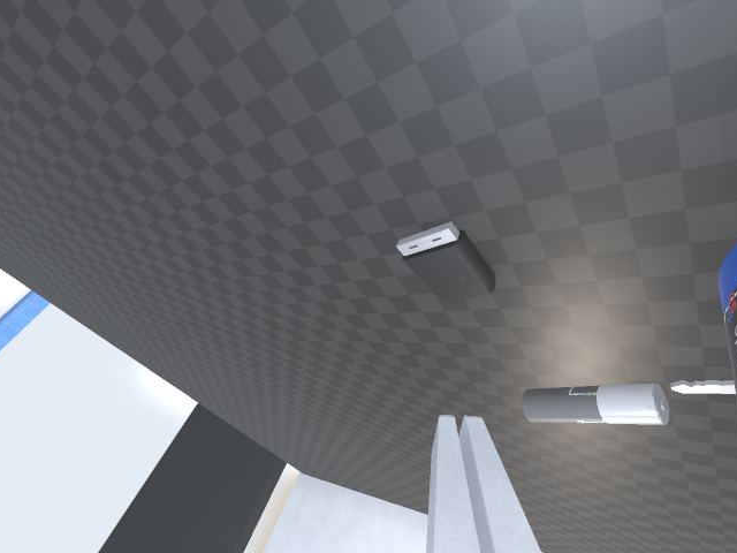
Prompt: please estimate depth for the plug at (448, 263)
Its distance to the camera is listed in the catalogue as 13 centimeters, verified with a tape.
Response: 13 centimeters.

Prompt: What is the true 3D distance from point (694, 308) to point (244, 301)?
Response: 20.4 centimeters.

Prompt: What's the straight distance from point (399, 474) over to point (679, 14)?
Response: 42.4 centimeters.

